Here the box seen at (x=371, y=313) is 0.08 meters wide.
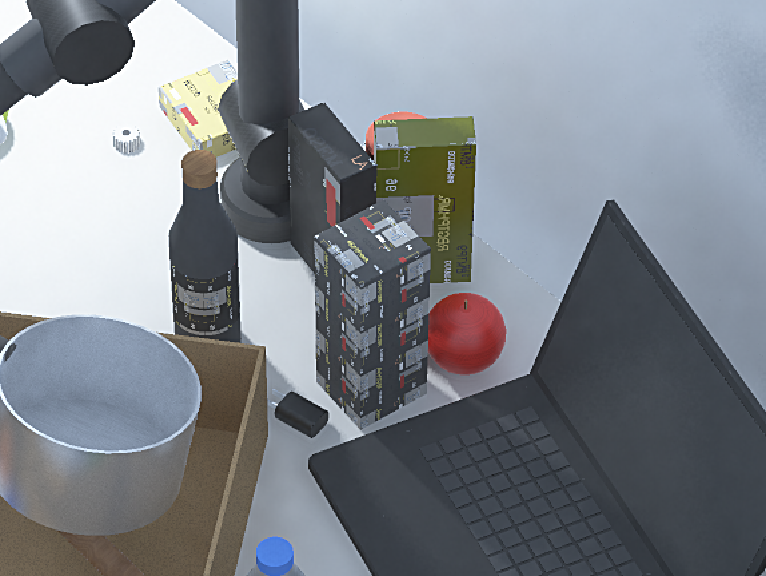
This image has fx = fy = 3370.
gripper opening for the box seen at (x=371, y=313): 0.08 meters.
